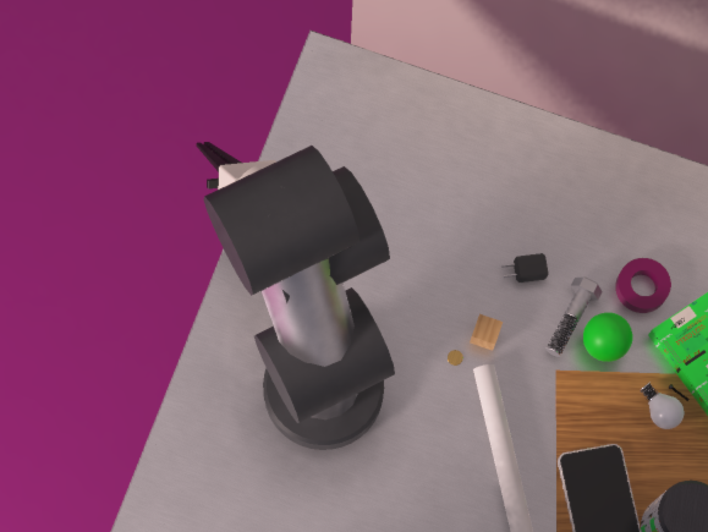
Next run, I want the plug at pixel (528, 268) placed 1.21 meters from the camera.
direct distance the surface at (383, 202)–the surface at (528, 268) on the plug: 0.19 meters.
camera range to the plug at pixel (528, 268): 1.96 meters.
